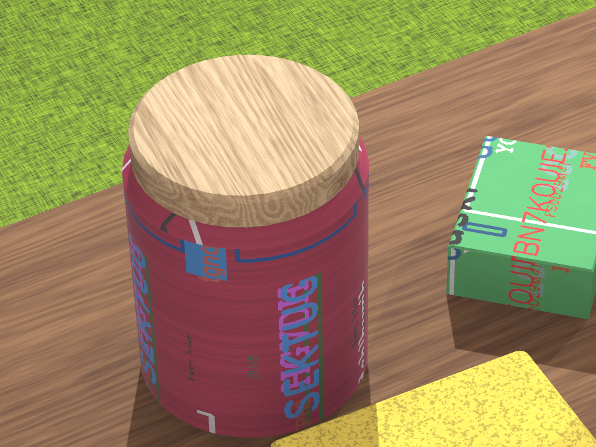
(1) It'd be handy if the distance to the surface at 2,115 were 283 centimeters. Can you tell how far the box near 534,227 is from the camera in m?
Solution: 0.867
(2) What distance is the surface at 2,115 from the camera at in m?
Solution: 2.365
